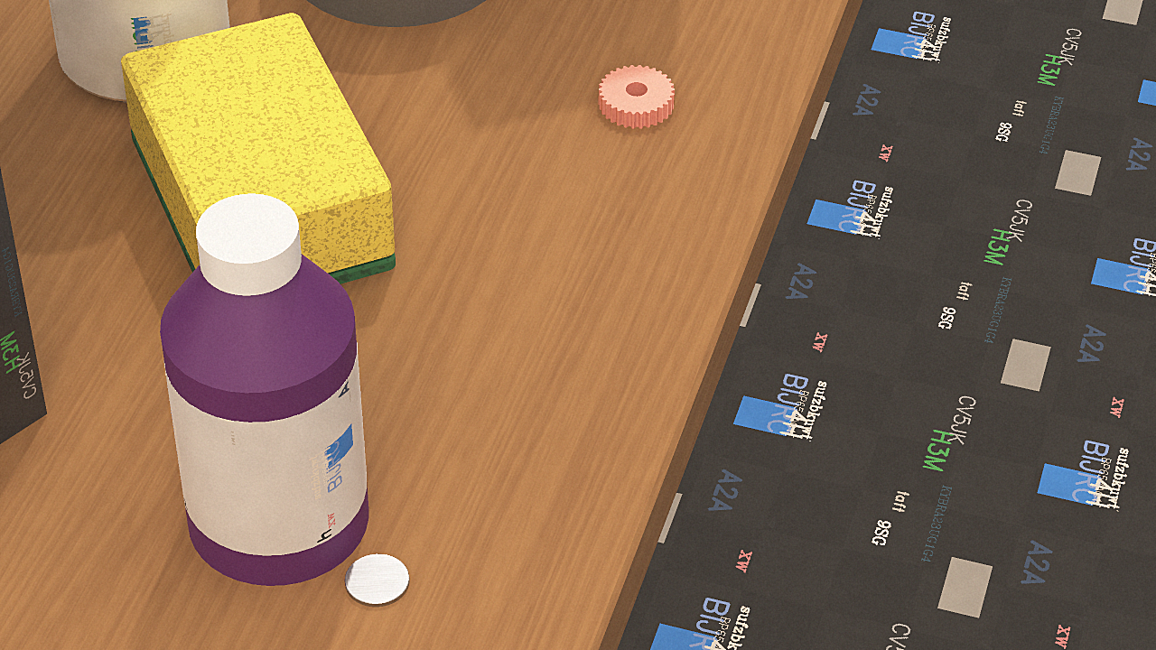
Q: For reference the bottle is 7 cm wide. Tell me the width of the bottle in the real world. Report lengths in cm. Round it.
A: 7
